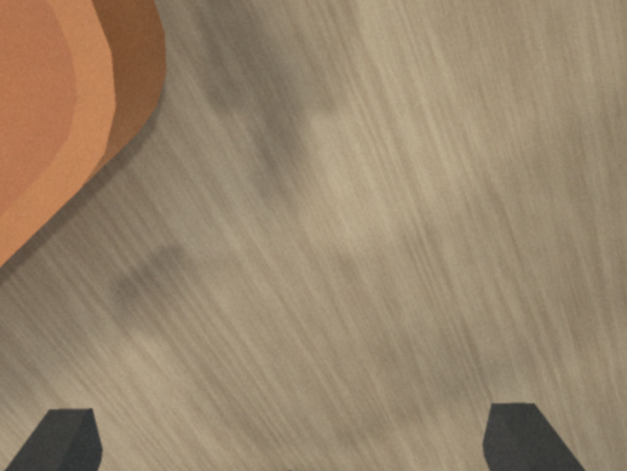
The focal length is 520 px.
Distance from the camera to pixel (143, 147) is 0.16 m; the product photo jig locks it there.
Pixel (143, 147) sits 0.16 m from the camera.
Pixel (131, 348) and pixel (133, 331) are 0.008 m apart.
